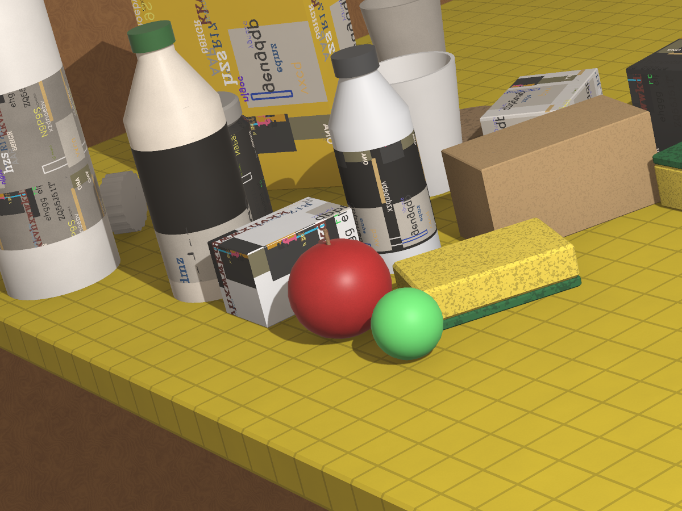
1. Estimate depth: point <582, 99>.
141.2 centimetres
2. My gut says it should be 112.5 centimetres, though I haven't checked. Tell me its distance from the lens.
141.2 centimetres
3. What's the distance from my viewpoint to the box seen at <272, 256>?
118.8 centimetres
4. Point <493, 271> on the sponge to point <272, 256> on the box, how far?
15.2 centimetres
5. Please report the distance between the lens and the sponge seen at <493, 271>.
112.2 centimetres
